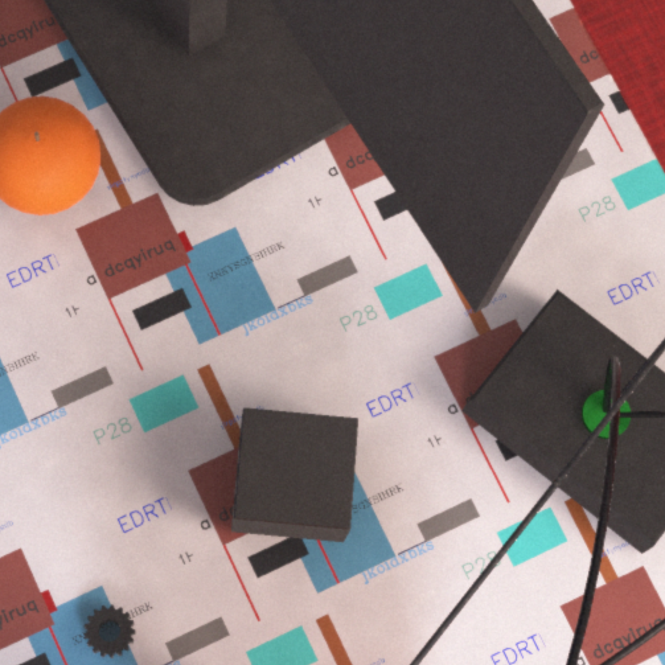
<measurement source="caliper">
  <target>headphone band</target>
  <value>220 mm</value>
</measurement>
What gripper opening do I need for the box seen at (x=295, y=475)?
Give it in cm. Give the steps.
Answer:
Depth ≈ 119.9 cm
Endpoints: (237, 469), (353, 480)
Size in the image = √((353 − 237)² + (480 − 469)²) = 117 px
Focal length ≈ 2230 px
Physical size = depth × size in the image ÷ focal length = 119.9 × 117 ÷ 2230 = 6.3 cm
